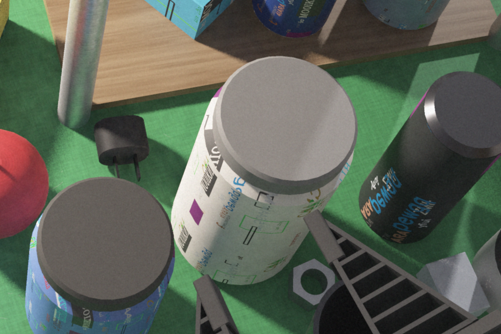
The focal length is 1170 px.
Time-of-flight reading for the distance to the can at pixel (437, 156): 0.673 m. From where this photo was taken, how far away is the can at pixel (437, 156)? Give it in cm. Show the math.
Distance ≈ 67.3 cm (given)
There's nothing to calculate: the depth is 67.3 cm.
